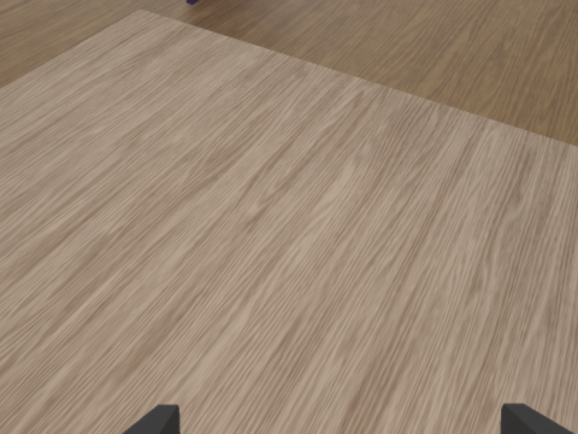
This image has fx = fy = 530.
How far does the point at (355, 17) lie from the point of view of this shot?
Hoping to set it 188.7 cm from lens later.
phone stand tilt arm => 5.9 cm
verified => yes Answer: It's about 250.9 cm away.
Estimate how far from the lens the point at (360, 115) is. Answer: 71.4 cm from the camera.
